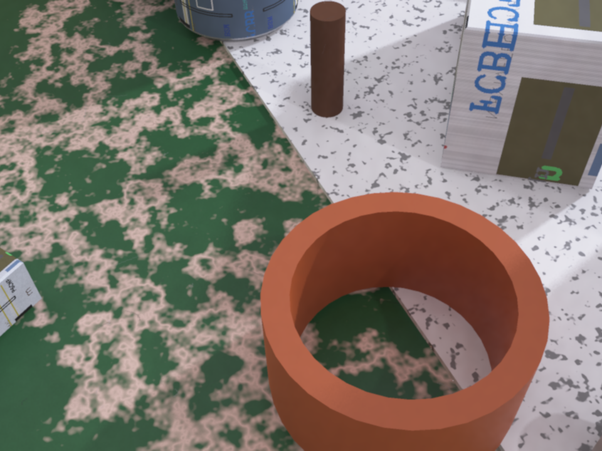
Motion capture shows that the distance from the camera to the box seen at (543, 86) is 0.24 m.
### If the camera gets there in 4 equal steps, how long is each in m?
0.06 m

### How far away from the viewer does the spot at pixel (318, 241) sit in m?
0.209 m

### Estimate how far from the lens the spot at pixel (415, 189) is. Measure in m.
0.272 m

